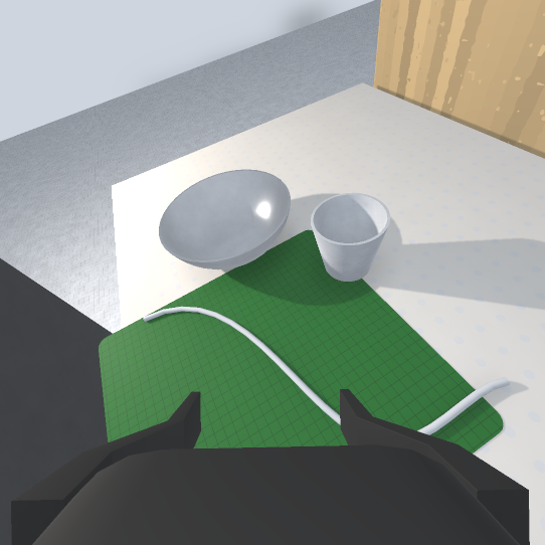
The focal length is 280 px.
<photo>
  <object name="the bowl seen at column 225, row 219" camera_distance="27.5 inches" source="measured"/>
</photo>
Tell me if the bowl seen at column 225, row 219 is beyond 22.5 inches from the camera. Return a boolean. True
